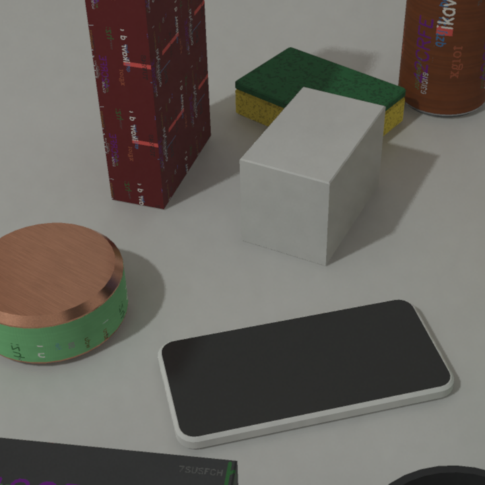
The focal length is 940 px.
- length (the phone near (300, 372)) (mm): 144
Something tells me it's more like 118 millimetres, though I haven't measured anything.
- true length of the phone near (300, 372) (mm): 144
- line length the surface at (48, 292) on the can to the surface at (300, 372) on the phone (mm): 139
